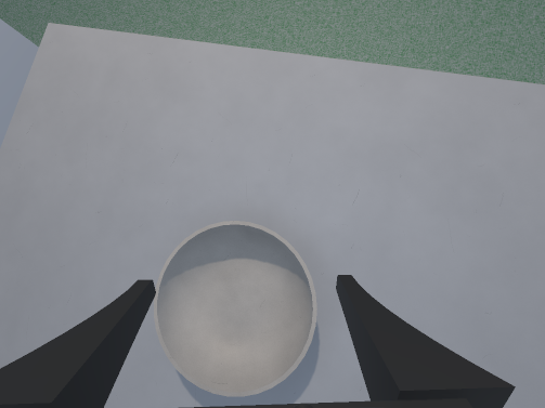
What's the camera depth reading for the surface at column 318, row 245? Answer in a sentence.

Seen from the camera, the surface at column 318, row 245 lies at a depth of 21.7 cm.

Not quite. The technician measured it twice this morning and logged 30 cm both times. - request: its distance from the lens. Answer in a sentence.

The camera is separated from the surface at column 318, row 245 by 30 cm.

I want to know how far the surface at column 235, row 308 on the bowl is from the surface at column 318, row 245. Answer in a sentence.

In the real scene, the surface at column 235, row 308 on the bowl and the surface at column 318, row 245 are separated by 12.6 cm, point to point.

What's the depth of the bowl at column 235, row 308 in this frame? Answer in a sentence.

The camera depth at the bowl at column 235, row 308 is 29.5 cm.

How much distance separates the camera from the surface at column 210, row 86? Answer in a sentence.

The range from the camera to the surface at column 210, row 86 is 35.2 cm.

